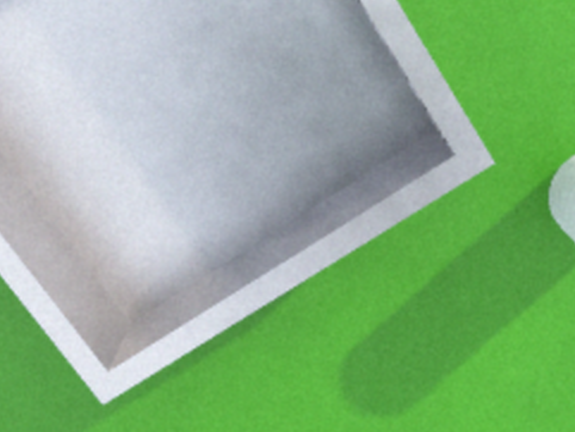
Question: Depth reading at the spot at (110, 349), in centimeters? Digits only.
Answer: 21.1

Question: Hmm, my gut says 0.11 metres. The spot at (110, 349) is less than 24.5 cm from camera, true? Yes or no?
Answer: Yes

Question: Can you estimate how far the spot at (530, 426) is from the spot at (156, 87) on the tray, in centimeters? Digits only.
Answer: 12.4

